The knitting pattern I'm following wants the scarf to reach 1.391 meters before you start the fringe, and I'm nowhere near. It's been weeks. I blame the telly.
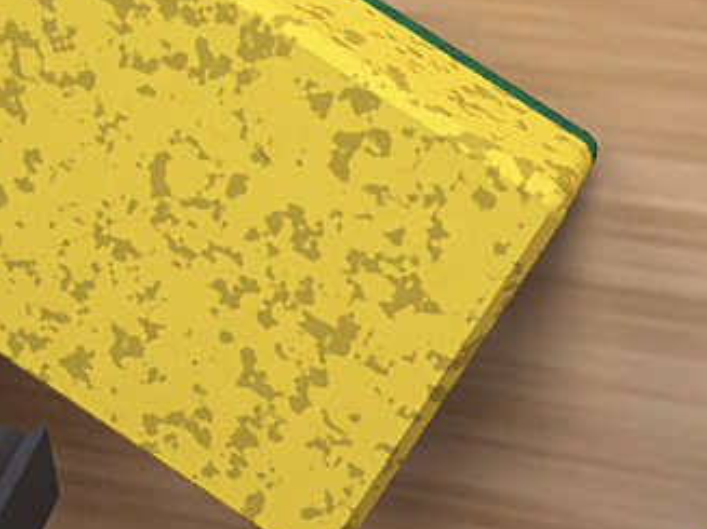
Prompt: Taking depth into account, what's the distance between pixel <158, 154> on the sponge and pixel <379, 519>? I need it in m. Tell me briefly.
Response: The straight-line distance between pixel <158, 154> on the sponge and pixel <379, 519> is 0.087 meters.

